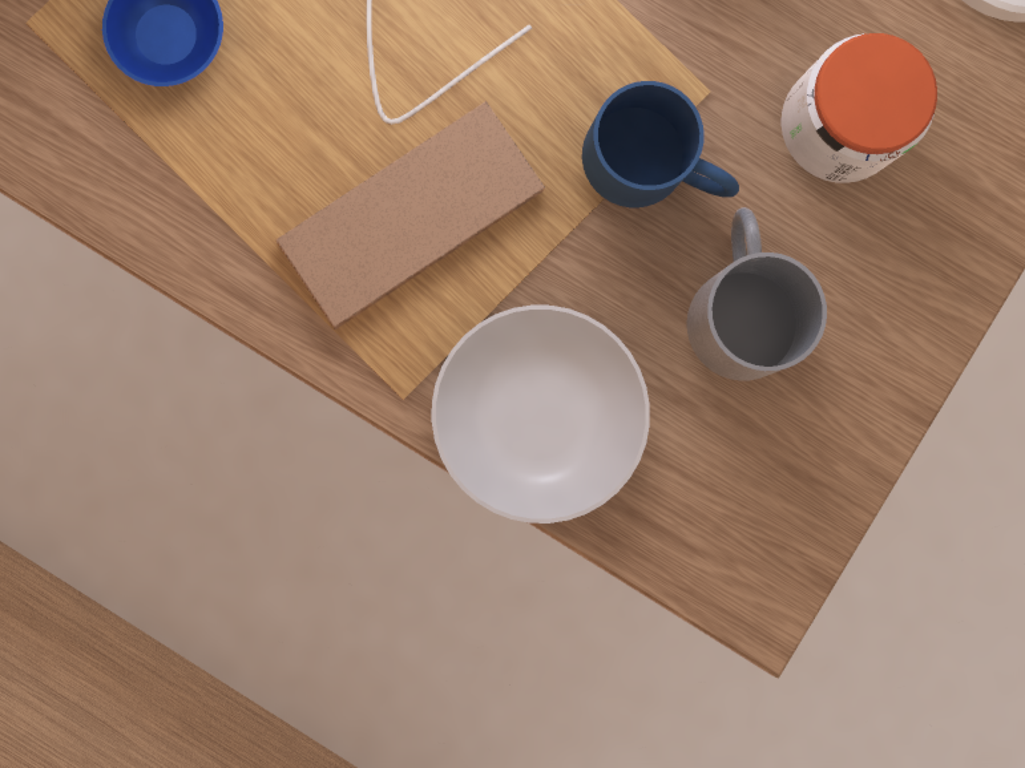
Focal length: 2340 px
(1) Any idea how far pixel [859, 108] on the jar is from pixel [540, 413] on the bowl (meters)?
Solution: 0.31
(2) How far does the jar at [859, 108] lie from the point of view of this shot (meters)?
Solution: 1.55
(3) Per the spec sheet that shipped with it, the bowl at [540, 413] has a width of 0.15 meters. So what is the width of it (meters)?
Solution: 0.15
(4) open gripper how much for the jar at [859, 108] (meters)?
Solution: 0.08
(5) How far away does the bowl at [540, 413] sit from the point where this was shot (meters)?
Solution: 1.65
